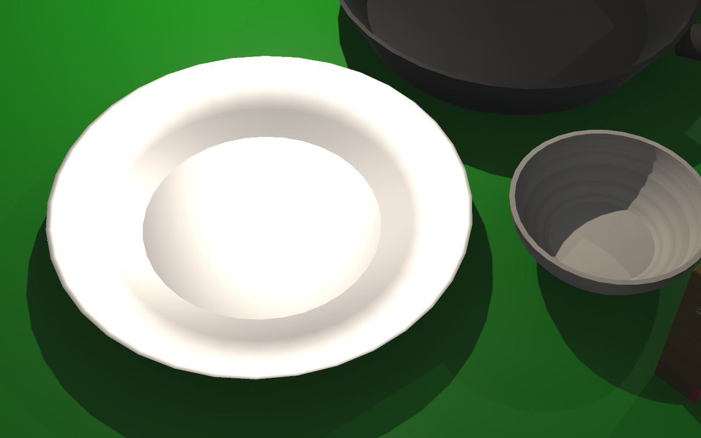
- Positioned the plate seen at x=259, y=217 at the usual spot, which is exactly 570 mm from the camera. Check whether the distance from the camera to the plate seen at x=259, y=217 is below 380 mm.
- No.
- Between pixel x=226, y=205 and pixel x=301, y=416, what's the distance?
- About 121 mm.
